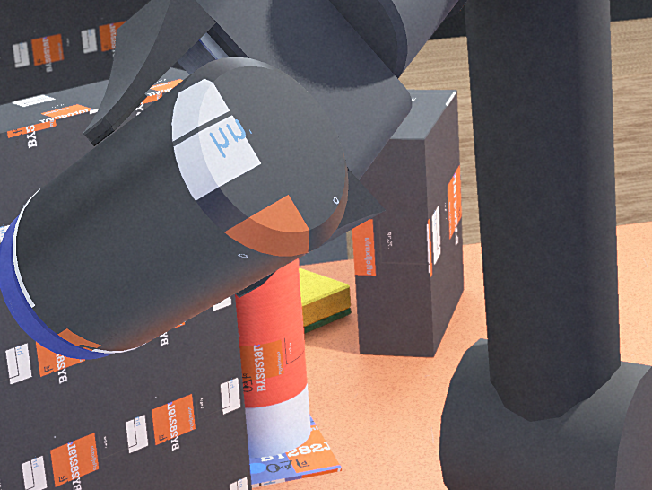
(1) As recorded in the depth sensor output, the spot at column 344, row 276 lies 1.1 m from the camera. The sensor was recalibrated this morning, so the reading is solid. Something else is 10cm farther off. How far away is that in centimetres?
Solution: It works out to 120cm.
